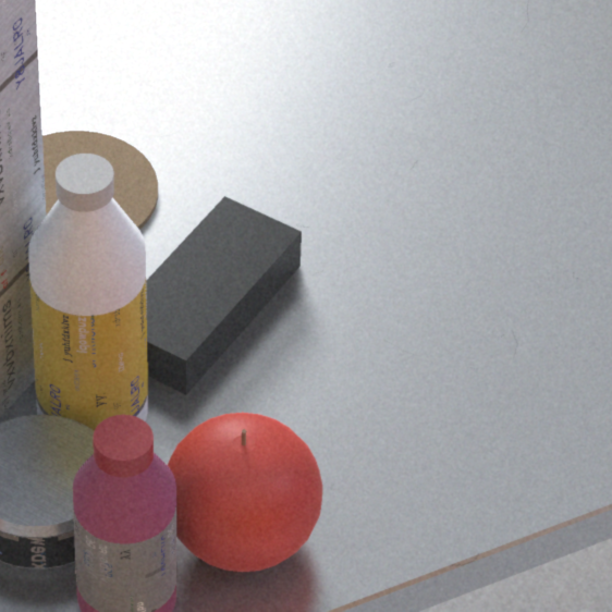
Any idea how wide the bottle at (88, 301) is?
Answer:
~0.2 ft
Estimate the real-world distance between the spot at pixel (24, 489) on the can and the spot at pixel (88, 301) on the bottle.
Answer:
~0.4 ft
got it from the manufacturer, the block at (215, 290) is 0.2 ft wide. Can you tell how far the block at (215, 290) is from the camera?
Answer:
~5.6 ft
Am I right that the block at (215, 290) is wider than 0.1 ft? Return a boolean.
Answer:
True
